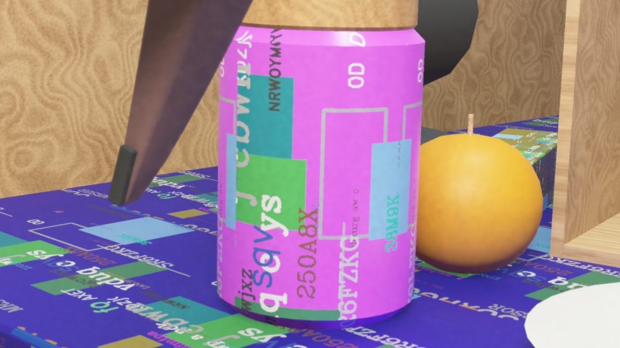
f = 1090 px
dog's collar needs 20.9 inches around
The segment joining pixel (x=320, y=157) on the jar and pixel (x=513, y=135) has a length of 12.8 inches.
